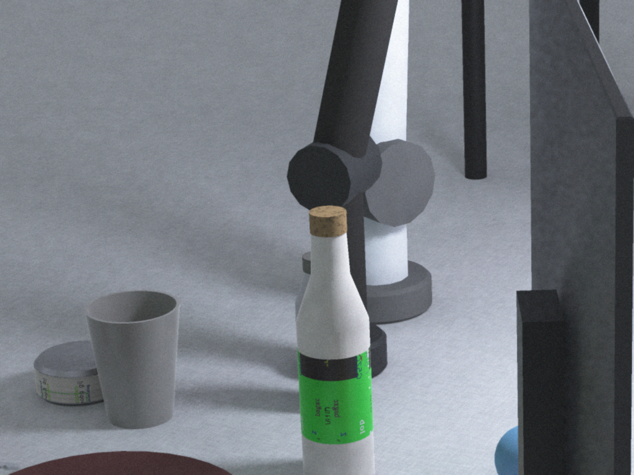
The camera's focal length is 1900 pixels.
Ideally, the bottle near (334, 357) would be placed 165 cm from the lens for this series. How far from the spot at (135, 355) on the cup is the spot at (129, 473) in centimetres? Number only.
13
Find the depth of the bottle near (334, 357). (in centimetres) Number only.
153
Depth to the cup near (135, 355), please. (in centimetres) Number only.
167
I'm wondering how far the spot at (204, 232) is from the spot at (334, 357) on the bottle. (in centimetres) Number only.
72
